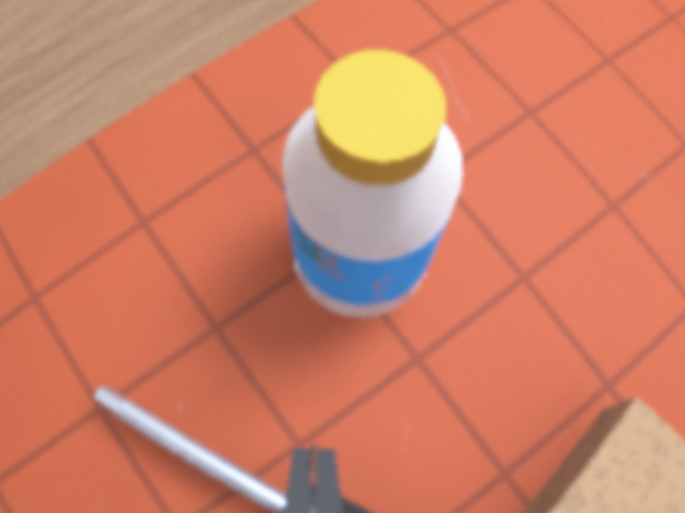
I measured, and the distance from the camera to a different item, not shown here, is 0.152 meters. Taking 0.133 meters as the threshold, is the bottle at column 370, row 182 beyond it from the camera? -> yes
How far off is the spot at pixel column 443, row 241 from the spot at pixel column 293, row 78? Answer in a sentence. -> I'd say 0.089 meters.
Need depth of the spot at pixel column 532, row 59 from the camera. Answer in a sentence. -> The depth is 0.282 meters.
